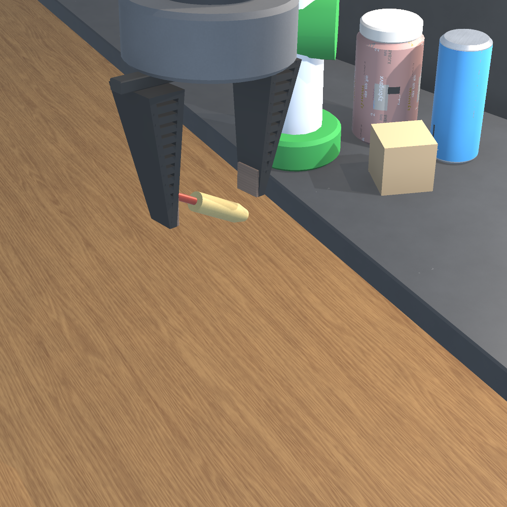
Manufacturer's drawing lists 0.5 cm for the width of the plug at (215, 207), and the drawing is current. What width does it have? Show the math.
True size ≈ 0.5 cm, as given
Answer: 0.5 cm
